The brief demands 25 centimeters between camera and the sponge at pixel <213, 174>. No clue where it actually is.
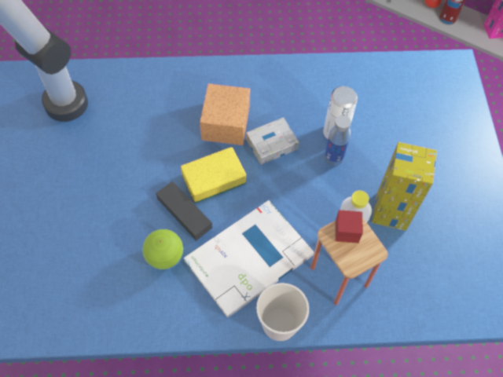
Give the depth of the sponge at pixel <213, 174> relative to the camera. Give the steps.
Actual size ~ 8.0 cm
Opposite edges: (206, 156), (220, 192)
Size in pixels = sqrt((220 - 206)**2 + (192 - 156)**2) = 39 px
Focal length ~ 610 px
Distance = focal length * actual size / size in pixels = 610 * 8.0 / 39 = 125.1 cm
